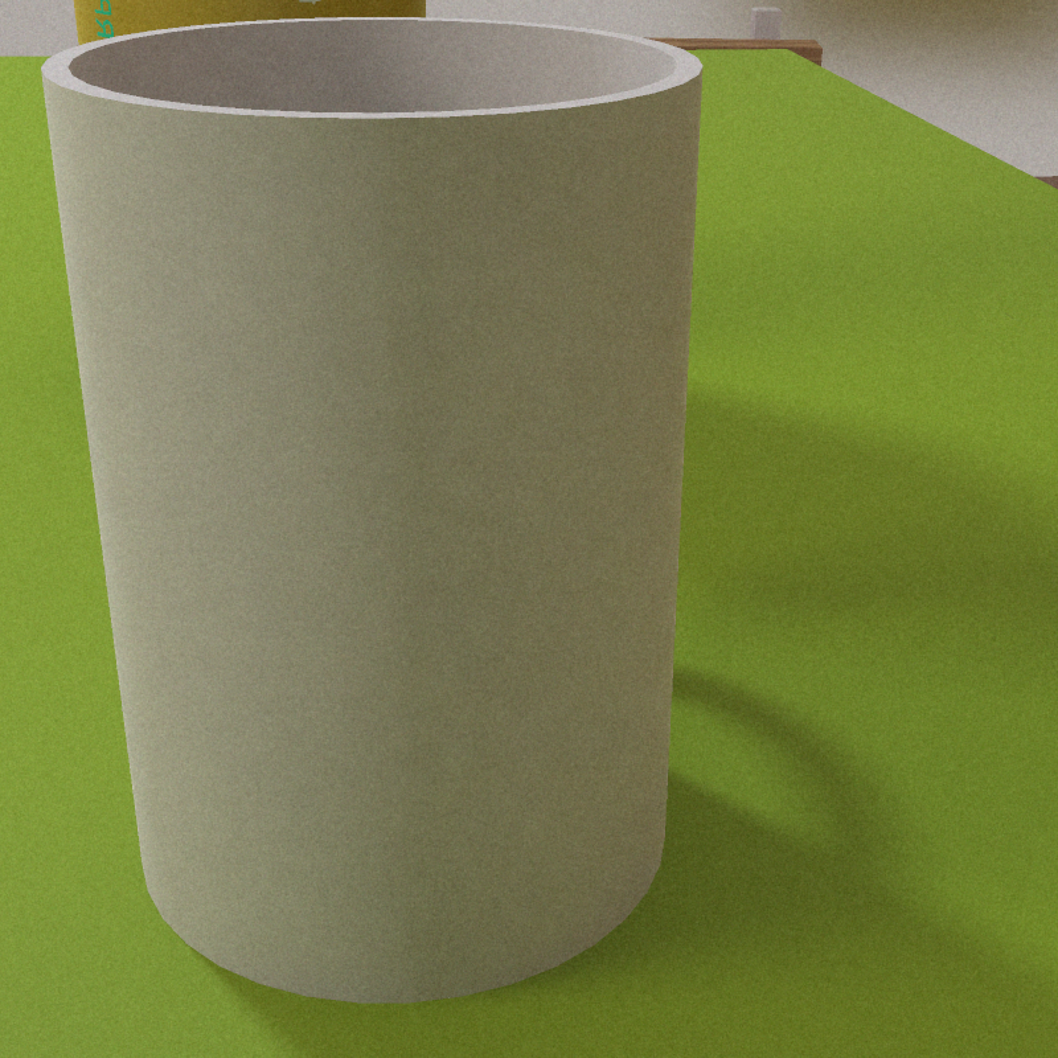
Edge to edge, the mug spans 7 centimeters.
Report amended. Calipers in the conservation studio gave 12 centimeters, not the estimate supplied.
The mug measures 12 centimeters across.
